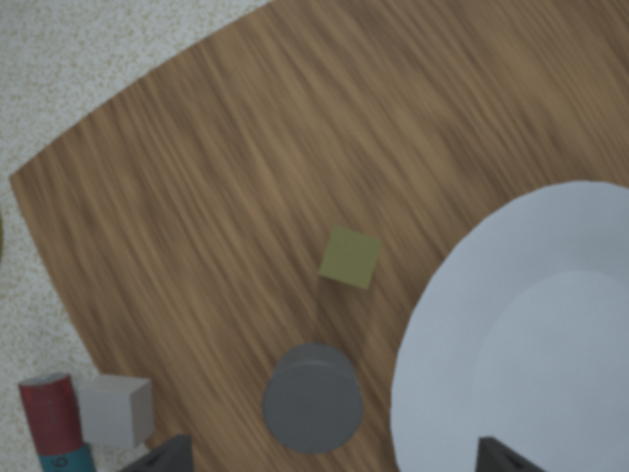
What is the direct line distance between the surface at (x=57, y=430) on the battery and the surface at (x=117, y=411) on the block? 0.044 m
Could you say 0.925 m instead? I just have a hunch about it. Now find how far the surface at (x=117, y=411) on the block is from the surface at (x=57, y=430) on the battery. 0.044 m
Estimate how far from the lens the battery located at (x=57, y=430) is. 0.2 m
